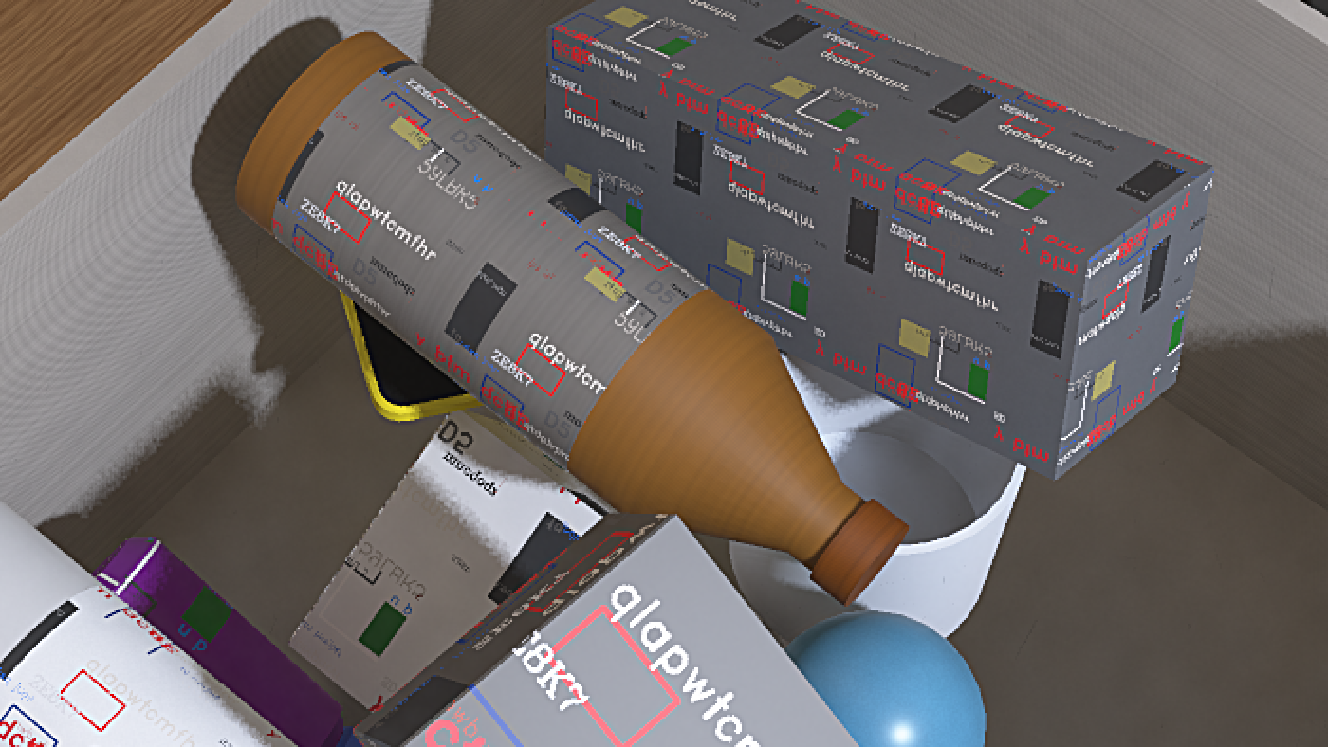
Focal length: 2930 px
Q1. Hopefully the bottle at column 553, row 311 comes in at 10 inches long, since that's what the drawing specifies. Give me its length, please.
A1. 8.8 inches.

